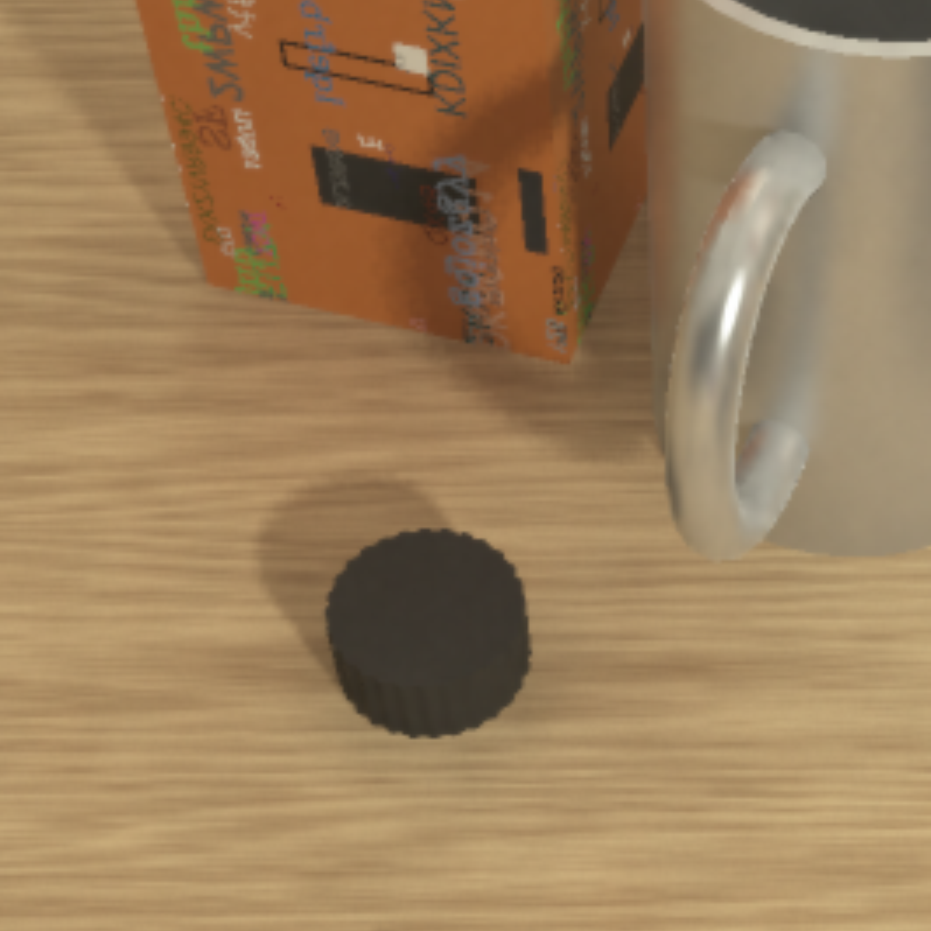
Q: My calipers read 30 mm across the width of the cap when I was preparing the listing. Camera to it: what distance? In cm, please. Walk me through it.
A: Physical size ≈ 3.0 cm (from the question)
Endpoints: (333, 647), (527, 619)
Apparent size = √((527 - 333)² + (647 - 619)²) = 196 px
Focal length ≈ 2180 px
Distance = focal length · physical size / apparent size = 2180 · 3.0 / 196 = 33.4 cm
